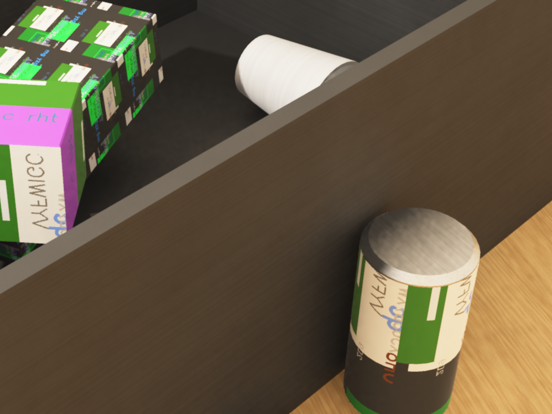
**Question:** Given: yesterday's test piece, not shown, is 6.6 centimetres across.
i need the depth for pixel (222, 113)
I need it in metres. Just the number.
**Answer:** 0.941

